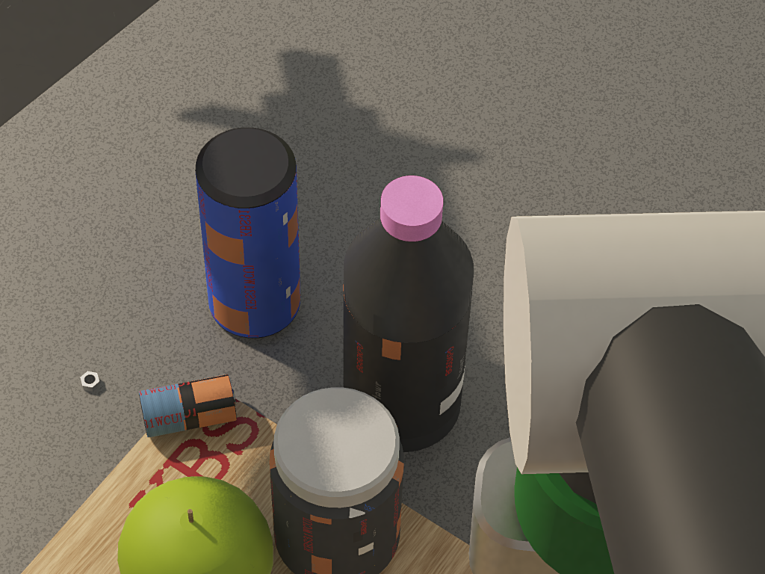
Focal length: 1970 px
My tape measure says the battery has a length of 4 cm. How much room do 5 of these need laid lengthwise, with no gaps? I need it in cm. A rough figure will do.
20 cm.
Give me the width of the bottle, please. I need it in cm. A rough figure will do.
5 cm.
